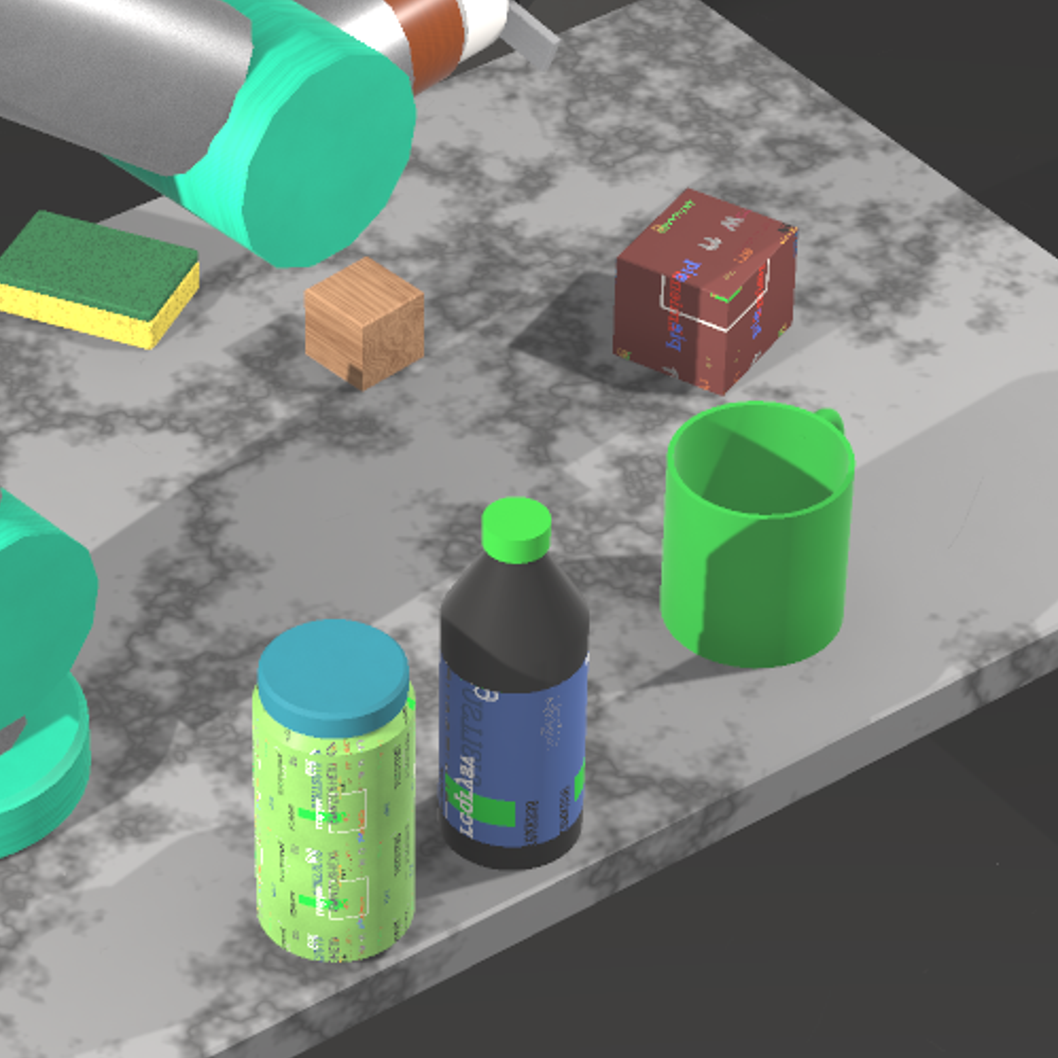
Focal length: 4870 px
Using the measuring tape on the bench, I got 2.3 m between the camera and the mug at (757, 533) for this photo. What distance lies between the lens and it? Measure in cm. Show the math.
Depth = 230.0 cm (given)
Answer: 230.0 cm
